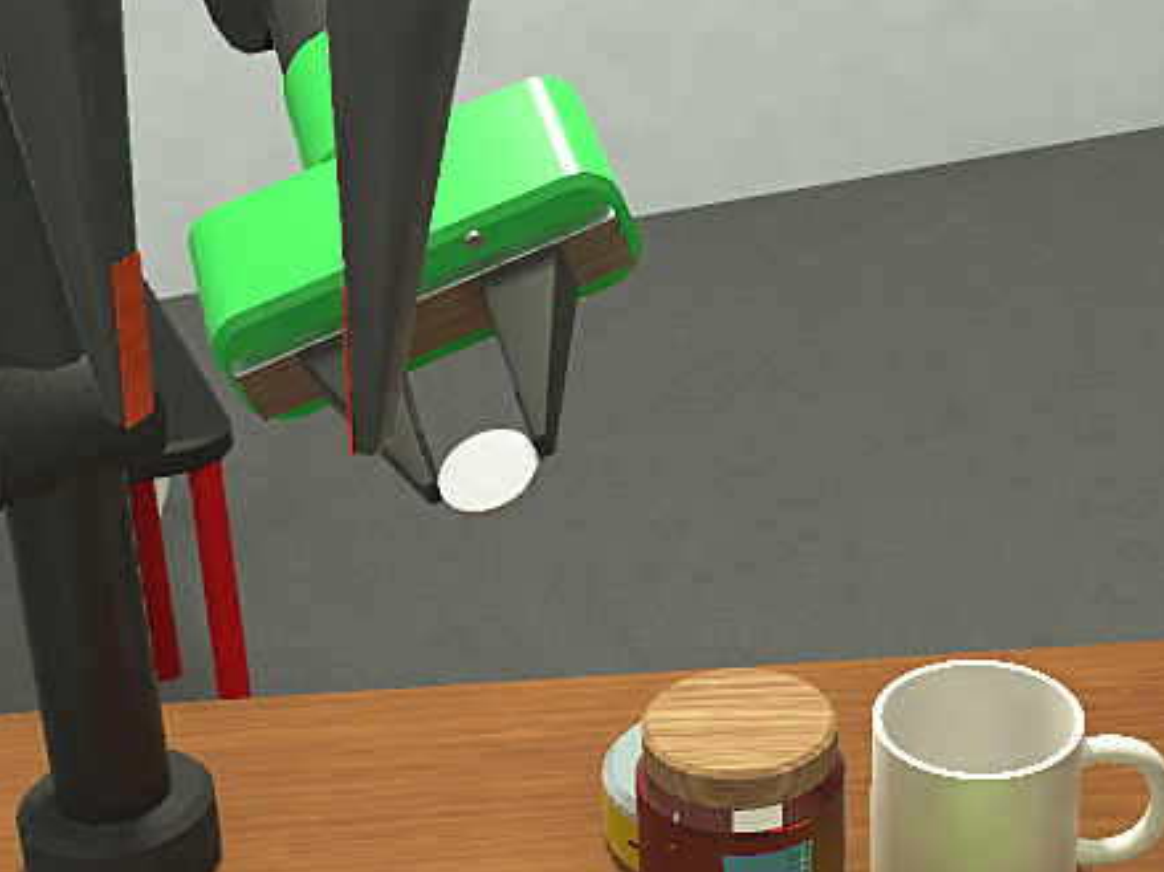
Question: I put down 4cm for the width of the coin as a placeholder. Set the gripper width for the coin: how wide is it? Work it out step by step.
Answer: Depth ≈ 56.0 cm
Edge pixels: (444, 494), (534, 449)
Apparent size = sqrt((534 - 444)^2 + (494 - 449)^2) = 101 px
Focal length ≈ 2320 px
Physical size = depth * apparent size / focal length = 56.0 * 101 / 2320 = 2.4 cm
